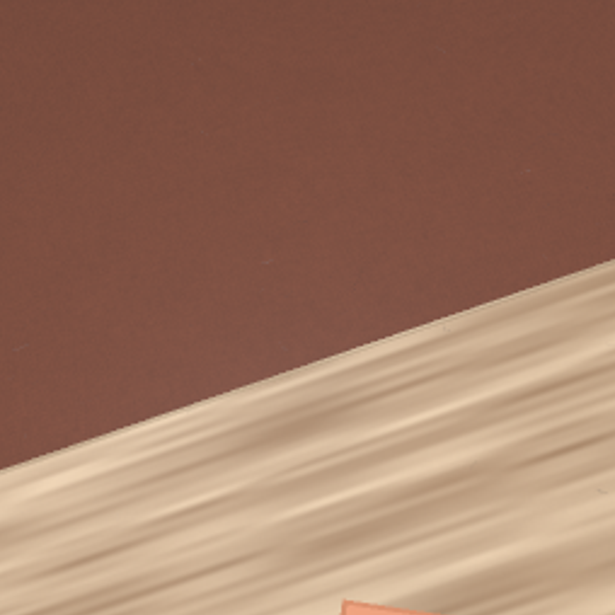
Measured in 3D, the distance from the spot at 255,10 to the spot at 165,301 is 42.1 centimeters.
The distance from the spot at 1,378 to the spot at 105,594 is 99.4 centimeters.
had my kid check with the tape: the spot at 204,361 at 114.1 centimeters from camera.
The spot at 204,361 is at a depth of 114.1 centimeters.
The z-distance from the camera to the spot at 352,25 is 133.1 centimeters.
